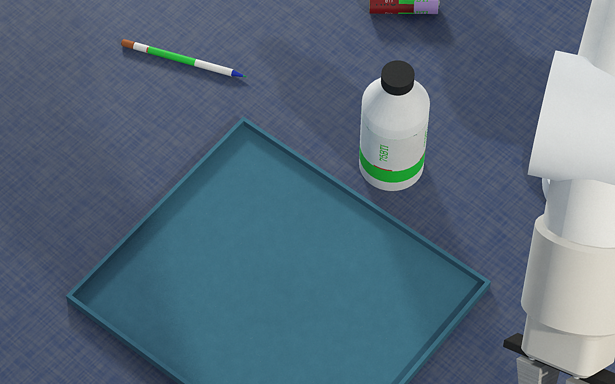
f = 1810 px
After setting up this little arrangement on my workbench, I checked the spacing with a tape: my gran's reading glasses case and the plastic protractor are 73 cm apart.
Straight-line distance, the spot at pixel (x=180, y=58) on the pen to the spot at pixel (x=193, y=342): 32 cm.
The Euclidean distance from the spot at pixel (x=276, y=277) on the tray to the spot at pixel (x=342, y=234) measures 8 cm.
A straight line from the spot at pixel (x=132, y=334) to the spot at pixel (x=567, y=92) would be 65 cm long.
